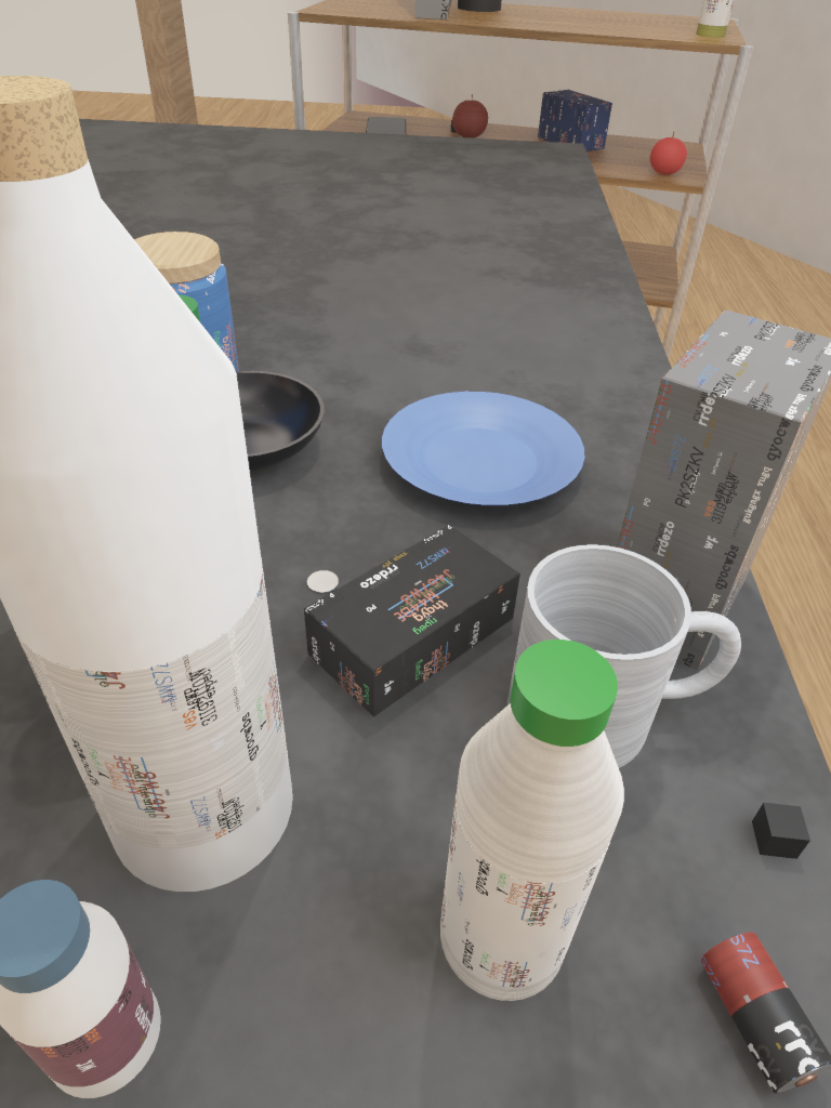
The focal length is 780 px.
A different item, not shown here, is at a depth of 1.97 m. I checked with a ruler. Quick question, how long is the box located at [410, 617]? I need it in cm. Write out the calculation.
Depth ≈ 45.8 cm
Endpoints: (326, 671), (491, 554)
Span in pixels = √((491 − 326)² + (671 − 554)²) = 202 px
Real span = depth × span in pixels / focal length = 45.8 × 202 / 780 = 11.9 cm
